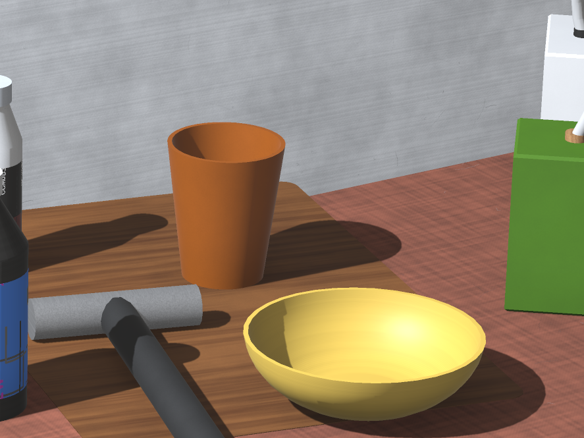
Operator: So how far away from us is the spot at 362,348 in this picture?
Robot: 237 cm
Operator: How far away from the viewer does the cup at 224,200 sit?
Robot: 245 cm
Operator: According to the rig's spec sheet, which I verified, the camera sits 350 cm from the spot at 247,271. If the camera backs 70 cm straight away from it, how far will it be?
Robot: 420 cm
